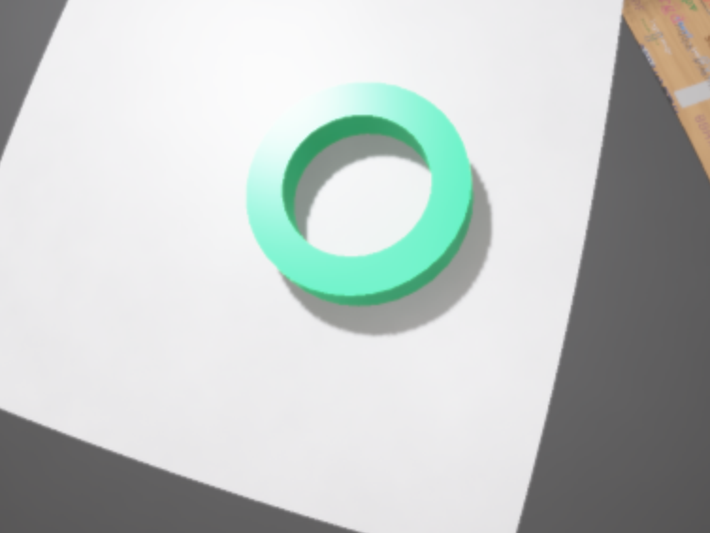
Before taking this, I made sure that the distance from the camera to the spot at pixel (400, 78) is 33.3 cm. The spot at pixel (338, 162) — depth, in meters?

about 0.328 meters

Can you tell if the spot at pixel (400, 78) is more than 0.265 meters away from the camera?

yes

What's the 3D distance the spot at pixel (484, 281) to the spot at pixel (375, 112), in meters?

about 0.081 meters

